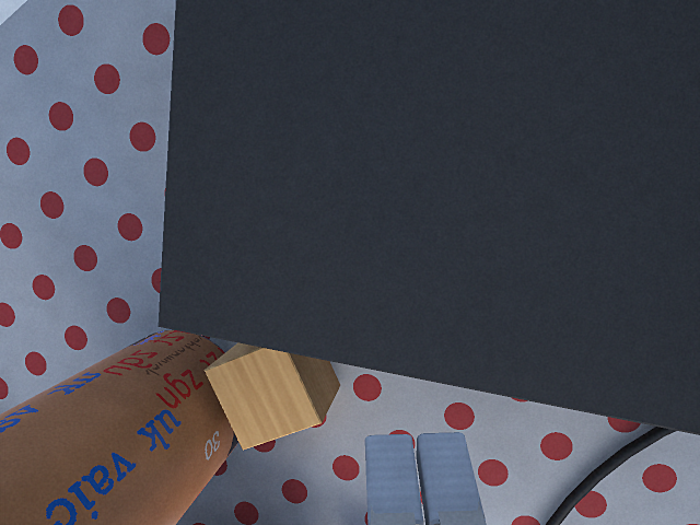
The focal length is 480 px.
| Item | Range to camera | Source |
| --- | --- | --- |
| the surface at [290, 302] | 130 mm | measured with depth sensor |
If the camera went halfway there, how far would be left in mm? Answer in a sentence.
It works out to 65 mm.
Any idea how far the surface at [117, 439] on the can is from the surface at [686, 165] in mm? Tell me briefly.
168 mm
